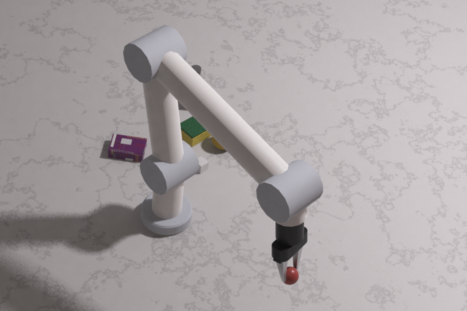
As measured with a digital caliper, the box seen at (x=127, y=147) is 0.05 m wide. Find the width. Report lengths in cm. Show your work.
Actual size = 5.0 cm (from the question)
There's nothing to calculate: the width is 5.0 cm.
